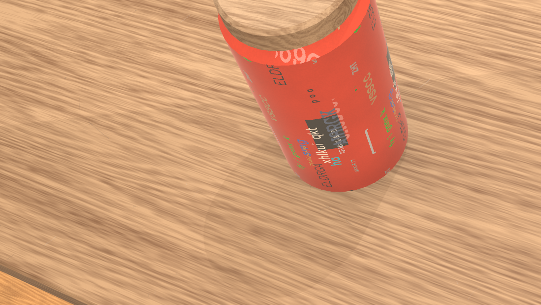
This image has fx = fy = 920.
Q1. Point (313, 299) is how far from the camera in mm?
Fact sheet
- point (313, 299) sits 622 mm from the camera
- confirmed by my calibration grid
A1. 622 mm

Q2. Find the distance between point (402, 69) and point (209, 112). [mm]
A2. 153 mm

